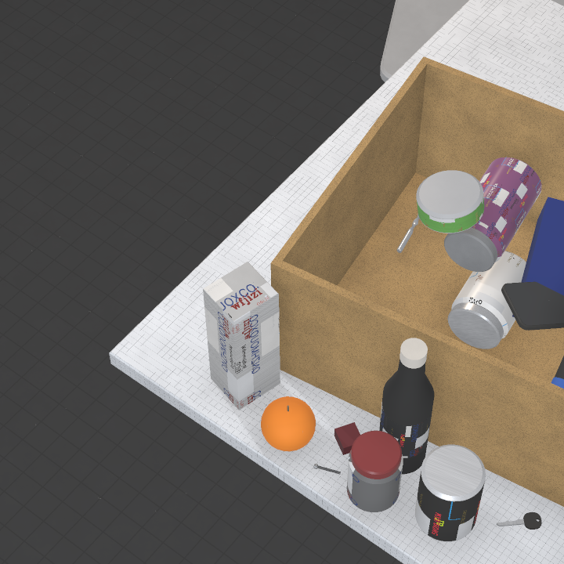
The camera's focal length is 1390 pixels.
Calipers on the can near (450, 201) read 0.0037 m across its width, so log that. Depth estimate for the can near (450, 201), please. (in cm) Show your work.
0.0037 m can't be right, so I'll go by the picture.
Real span ~ 8.3 cm
Edges: (417, 201), (483, 201)
Span in pixels = 483 - 417 = 66 px
Depth = focal length * real span / span in pixels = 1390 * 8.3 / 66 = 174.8 cm
